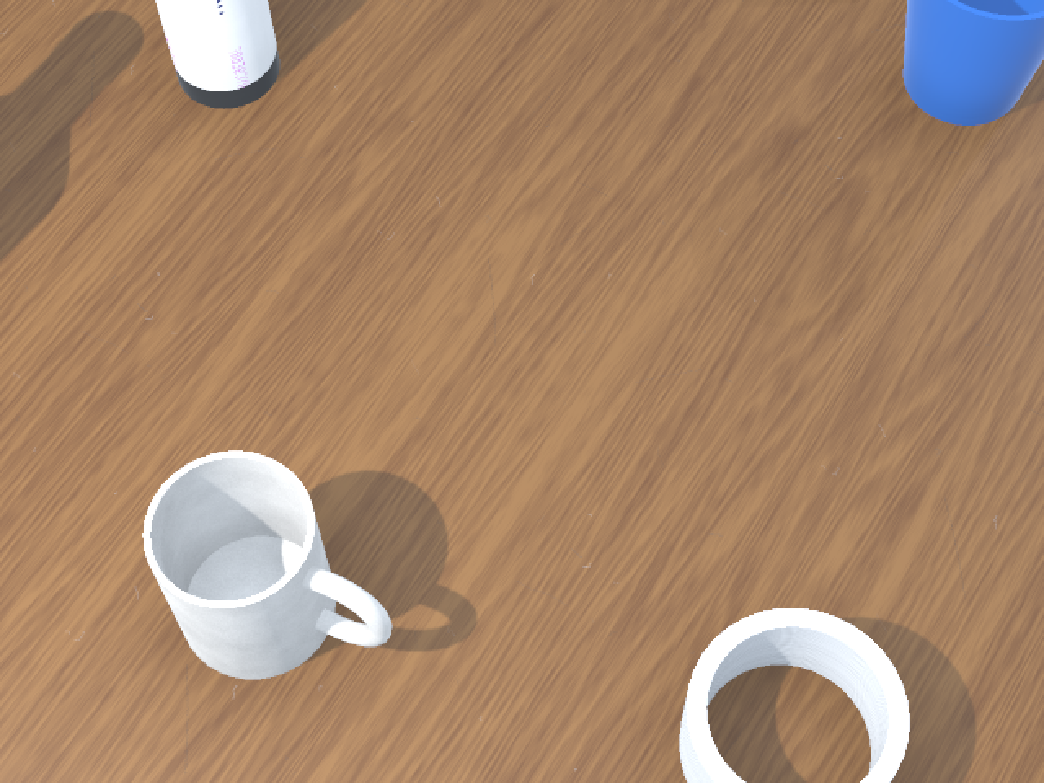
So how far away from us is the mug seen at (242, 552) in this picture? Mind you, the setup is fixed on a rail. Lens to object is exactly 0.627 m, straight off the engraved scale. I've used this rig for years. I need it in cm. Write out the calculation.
Distance ≈ 62.7 cm (given)
Answer: 62.7 cm
